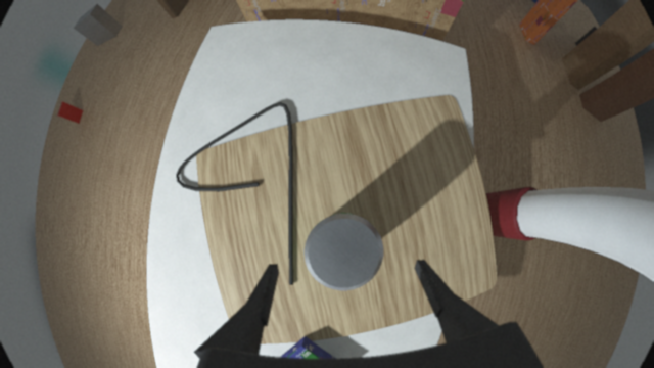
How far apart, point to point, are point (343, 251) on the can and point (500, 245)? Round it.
The direct distance between point (343, 251) on the can and point (500, 245) works out to 123 centimetres.
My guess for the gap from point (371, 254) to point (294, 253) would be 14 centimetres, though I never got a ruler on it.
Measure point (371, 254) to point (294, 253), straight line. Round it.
Measured point to point, point (371, 254) and point (294, 253) are 15 centimetres apart.
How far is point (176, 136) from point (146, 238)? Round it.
The distance from point (176, 136) to point (146, 238) is 121 centimetres.
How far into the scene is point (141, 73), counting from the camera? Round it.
The distance between the lens and point (141, 73) is 124 centimetres.
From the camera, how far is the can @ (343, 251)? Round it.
The z-distance from the camera to the can @ (343, 251) is 17 centimetres.
